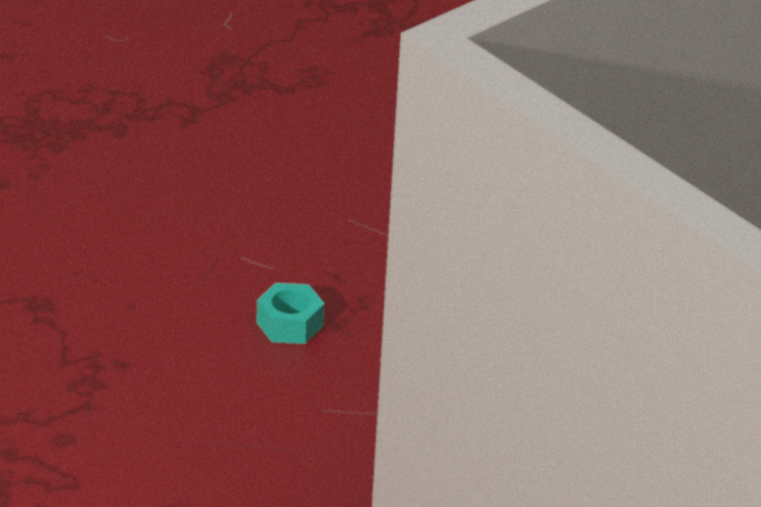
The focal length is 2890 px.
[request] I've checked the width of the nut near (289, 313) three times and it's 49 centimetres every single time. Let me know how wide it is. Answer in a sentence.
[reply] That 49 centimetres doesn't fit this picture. I'd estimate 1.8 centimetres.
